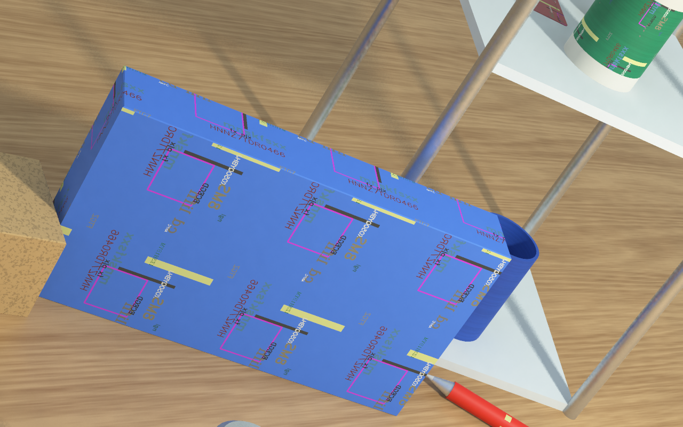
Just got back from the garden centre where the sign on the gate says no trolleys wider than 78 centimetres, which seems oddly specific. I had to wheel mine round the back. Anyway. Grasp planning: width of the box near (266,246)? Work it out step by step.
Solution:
Depth ≈ 117.6 cm
Edge pixels: (230, 360), (317, 143)
Size in pixels = √((317 - 230)² + (360 - 143)²) = 234 px
Focal length ≈ 1490 px
True size = depth · size in pixels / focal length = 117.6 · 234 / 1490 = 18.5 cm
